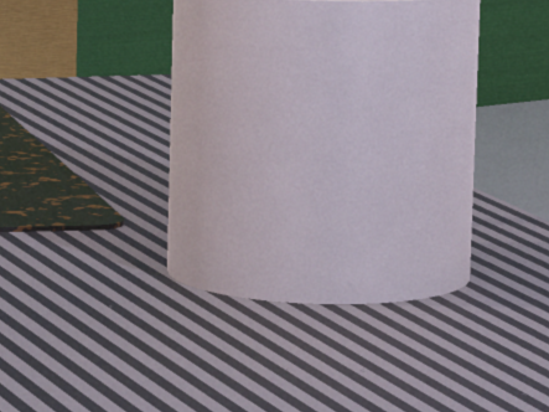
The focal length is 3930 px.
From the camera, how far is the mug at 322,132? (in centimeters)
104.3 cm.
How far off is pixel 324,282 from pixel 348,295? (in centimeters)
0.8 cm.
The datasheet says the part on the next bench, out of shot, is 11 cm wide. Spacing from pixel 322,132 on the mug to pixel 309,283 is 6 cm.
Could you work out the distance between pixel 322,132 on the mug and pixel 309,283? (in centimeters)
6 cm.
